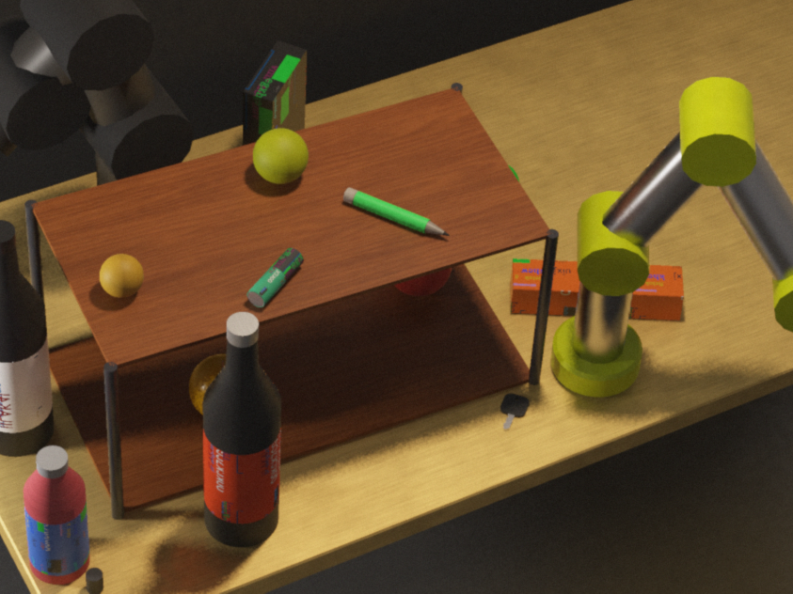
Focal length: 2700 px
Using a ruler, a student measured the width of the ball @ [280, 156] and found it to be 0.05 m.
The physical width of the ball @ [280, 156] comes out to 0.05 m.
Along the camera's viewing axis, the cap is 2.42 m out.
